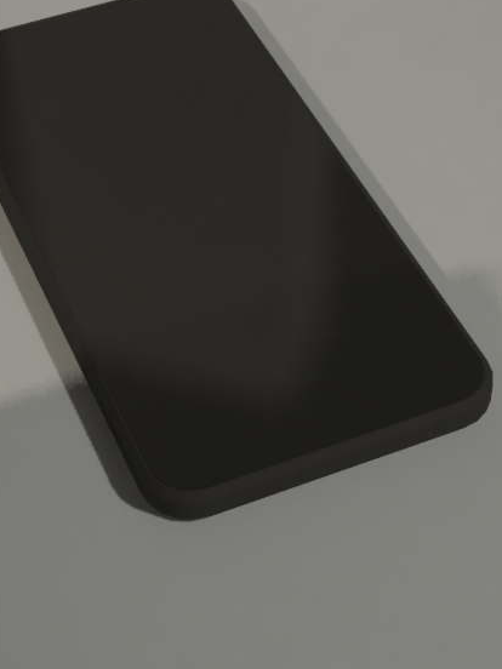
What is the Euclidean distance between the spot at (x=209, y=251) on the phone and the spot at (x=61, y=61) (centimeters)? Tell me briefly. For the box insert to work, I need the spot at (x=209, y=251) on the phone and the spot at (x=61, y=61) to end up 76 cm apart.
Roughly 7.6 cm.
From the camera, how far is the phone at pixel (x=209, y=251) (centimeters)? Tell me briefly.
Approximately 37.6 cm.
